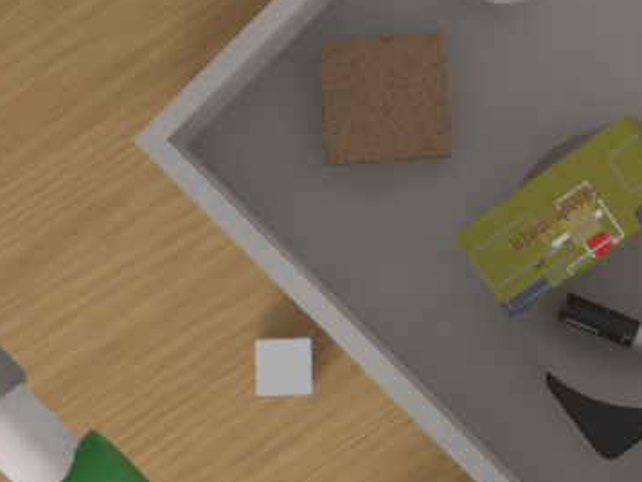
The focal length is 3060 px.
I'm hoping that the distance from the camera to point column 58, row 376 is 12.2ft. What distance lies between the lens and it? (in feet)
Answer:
Around 6.4ft.
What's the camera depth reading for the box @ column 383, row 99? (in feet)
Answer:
I'd estimate 6.3ft.
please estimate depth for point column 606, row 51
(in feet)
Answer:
Close to 6.4ft.
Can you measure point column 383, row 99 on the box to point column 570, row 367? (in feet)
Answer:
roughly 0.7ft
